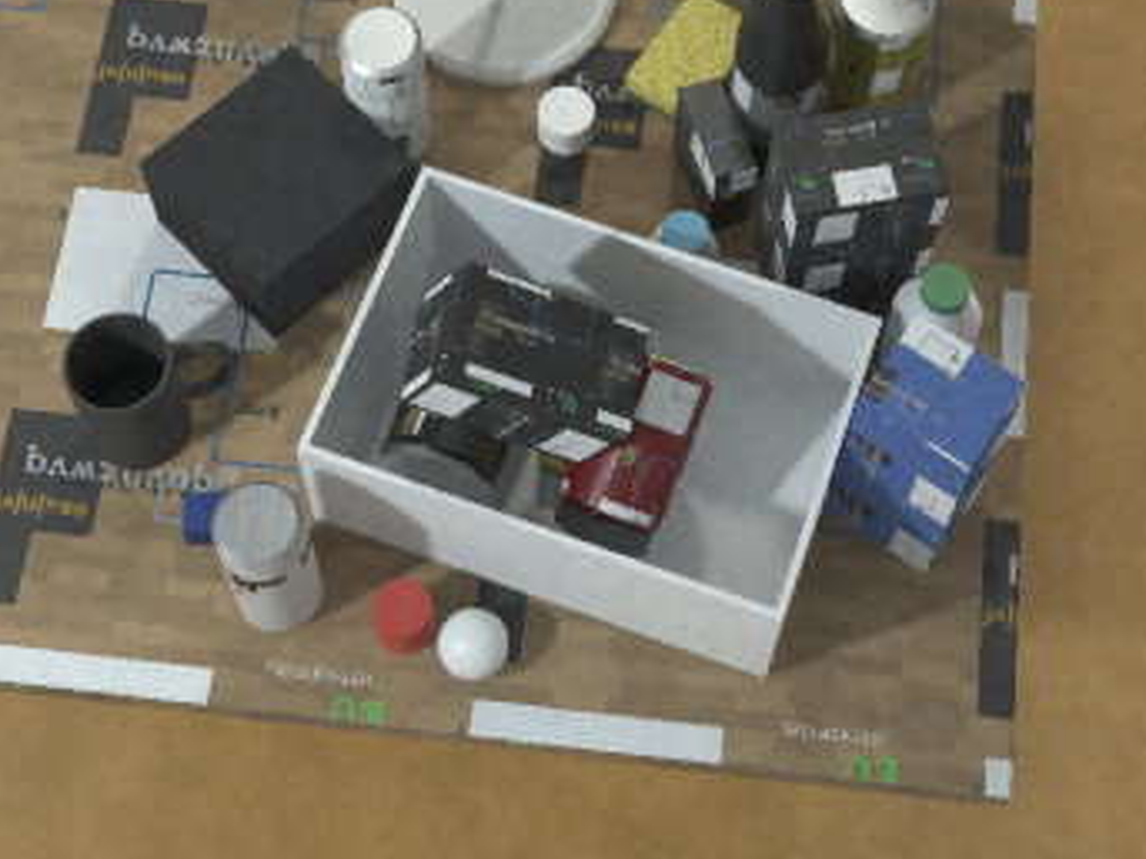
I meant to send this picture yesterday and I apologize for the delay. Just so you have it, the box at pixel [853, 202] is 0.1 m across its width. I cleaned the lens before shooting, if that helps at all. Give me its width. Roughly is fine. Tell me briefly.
0.1 m, as you mentioned.
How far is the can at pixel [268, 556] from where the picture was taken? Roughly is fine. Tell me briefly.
1.3 m from the camera.
